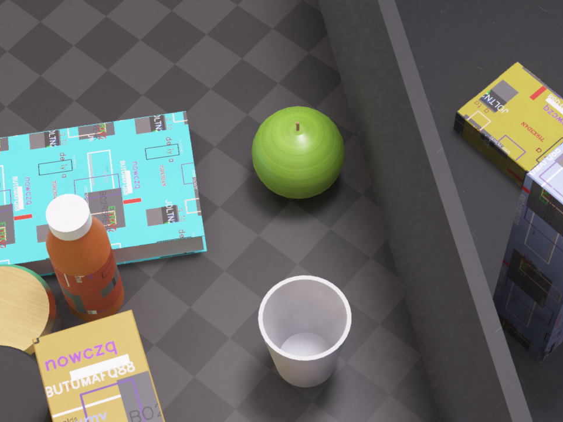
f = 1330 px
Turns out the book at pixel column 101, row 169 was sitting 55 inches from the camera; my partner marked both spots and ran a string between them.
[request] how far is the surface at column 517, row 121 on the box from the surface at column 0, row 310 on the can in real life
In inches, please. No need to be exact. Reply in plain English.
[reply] 22 inches
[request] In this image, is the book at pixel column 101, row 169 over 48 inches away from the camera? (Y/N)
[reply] Y
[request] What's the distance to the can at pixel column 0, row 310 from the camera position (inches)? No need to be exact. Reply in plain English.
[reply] The depth is 52 inches.
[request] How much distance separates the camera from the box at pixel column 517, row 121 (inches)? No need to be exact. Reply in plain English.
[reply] That's 55 inches.
